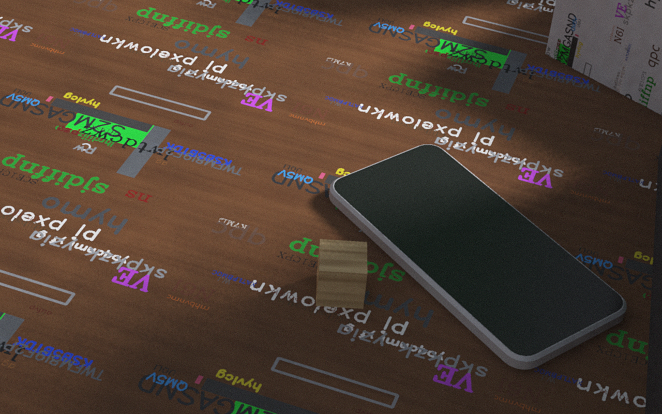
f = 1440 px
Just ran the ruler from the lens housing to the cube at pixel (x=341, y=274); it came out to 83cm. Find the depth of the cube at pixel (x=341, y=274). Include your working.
Distance = 83.0 cm, as given
There's nothing to calculate: the depth is 83.0 cm.
